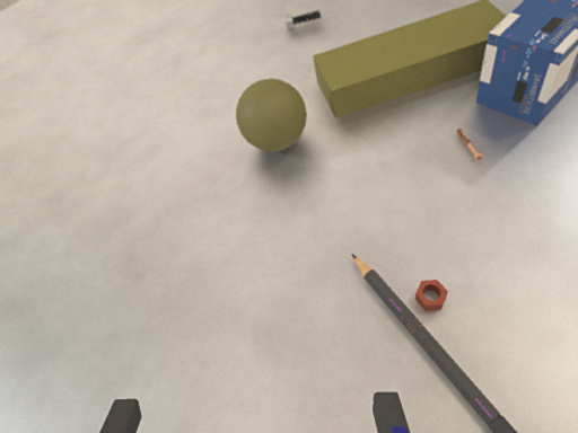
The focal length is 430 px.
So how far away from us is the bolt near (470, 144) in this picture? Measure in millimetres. 319
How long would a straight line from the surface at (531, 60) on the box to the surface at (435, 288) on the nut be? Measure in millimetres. 170
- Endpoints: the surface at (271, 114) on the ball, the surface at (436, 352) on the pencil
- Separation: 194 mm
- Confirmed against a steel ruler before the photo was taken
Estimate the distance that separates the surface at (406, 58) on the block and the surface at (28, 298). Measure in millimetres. 348
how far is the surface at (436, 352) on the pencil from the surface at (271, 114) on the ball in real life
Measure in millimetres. 194
